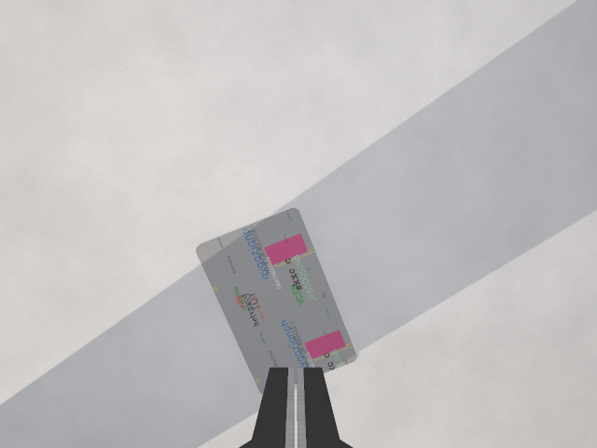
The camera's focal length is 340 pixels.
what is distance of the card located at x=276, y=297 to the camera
approximately 0.168 m
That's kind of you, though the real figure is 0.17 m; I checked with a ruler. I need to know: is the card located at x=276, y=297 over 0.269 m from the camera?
no
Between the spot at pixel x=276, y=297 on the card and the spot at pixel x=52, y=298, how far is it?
approximately 0.112 m
